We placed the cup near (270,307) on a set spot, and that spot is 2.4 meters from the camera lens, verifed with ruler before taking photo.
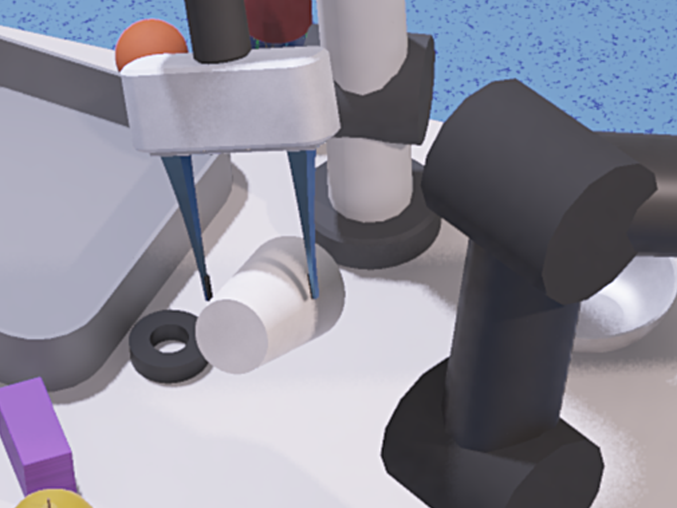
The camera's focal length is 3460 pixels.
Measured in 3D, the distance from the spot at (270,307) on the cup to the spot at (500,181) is 0.2 meters.
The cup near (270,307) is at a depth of 2.4 meters.
